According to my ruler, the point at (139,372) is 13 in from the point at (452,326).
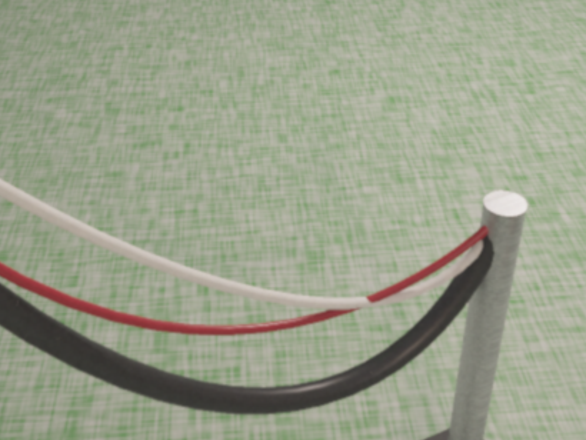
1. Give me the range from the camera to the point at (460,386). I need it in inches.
It's 17.3 in away.
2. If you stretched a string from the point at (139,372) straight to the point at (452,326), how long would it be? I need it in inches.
I get 13 in.
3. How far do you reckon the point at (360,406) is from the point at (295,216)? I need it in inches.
8.3 in
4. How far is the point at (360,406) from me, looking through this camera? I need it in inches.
The camera is 21.4 in from the point at (360,406).
